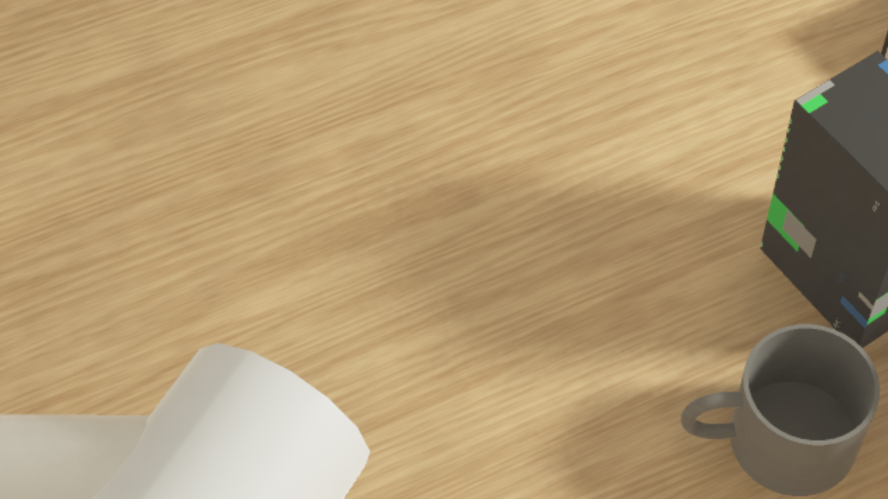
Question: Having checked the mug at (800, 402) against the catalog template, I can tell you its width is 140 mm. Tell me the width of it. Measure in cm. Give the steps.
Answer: Actual size ≈ 14.0 cm (as stated)
So the width is 14.0 cm.
